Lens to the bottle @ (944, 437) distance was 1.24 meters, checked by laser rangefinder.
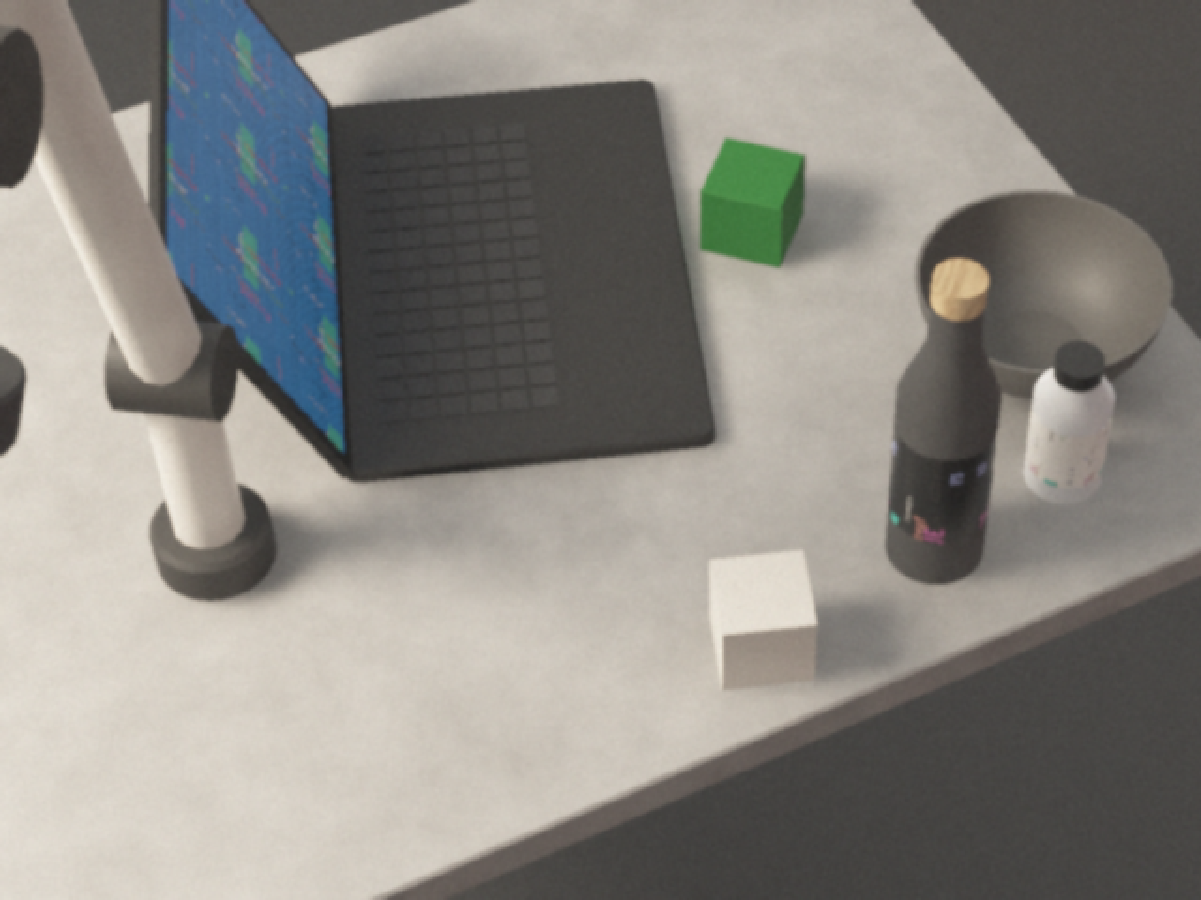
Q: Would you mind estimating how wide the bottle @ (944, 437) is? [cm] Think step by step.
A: Depth ≈ 124.0 cm, as given
Edge pixels: (894, 417), (997, 426)
Span in pixels = √((997 − 894)² + (426 − 417)²) = 103 px
Focal length ≈ 2610 px
Actual span = depth × span in pixels ÷ focal length = 124.0 × 103 ÷ 2610 = 4.9 cm
